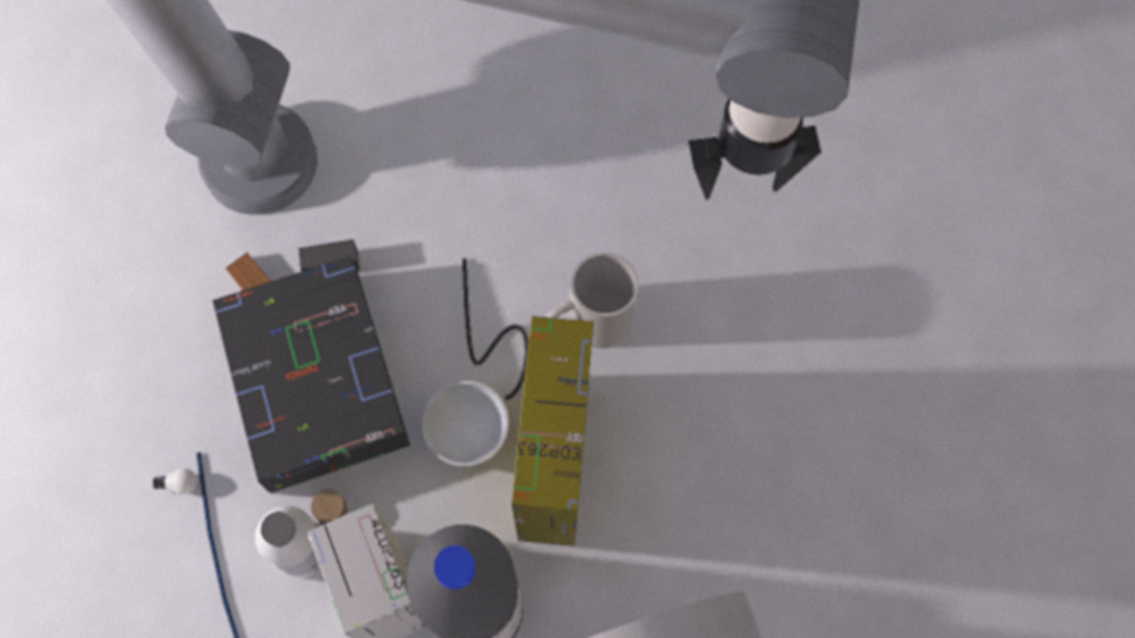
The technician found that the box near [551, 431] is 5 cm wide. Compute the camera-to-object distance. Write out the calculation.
Real size = 5.0 cm (your figure)
Edge pixels: (521, 428), (583, 433)
Size in the image = sqrt((583 - 521)^2 + (433 - 428)^2) = 62 px
Focal length: about 1250 px
Distance = focal length * real size / size in the image = 1250 * 5.0 / 62 = 100.8 cm
